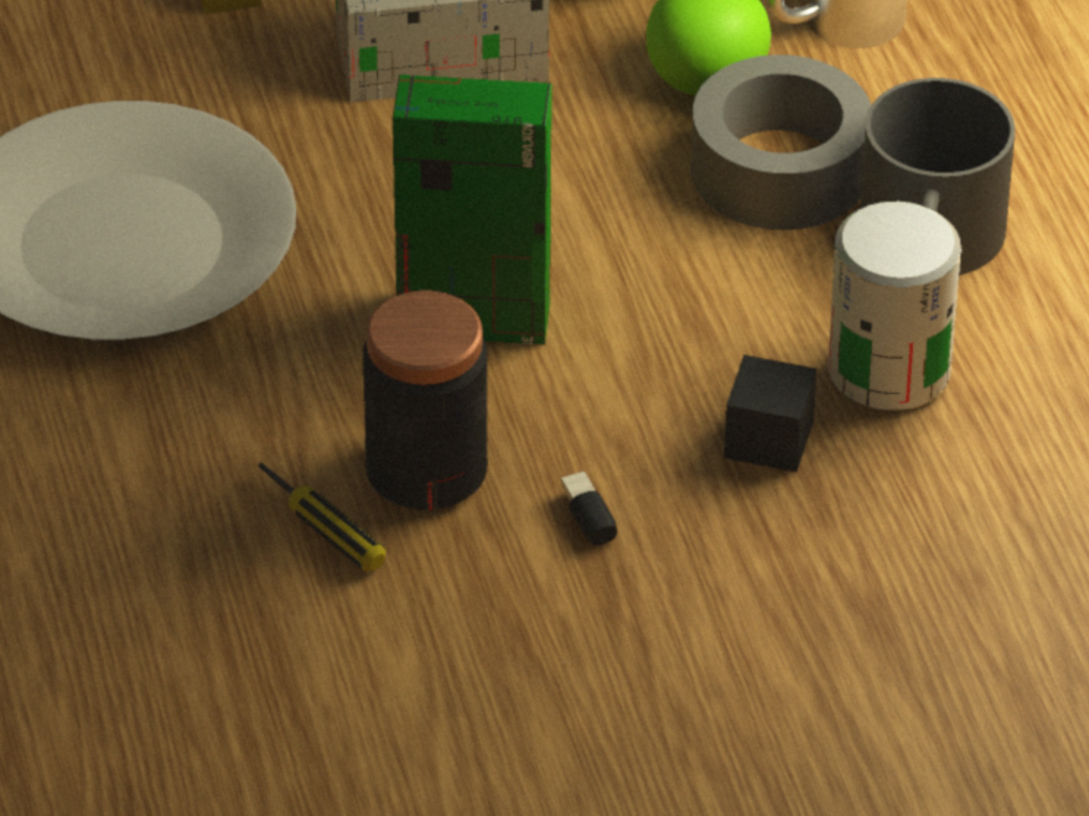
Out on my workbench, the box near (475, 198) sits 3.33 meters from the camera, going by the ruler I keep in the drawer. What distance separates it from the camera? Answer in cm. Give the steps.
Depth ≈ 333.0 cm (from the question)
Answer: 333.0 cm
